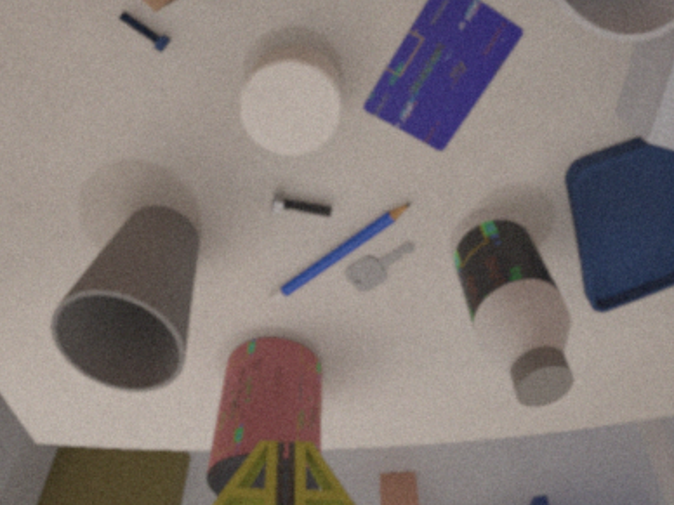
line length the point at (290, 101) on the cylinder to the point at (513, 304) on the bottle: 15 cm.
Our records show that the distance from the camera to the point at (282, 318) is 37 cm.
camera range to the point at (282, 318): 37 cm.
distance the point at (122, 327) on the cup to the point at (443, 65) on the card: 24 cm.
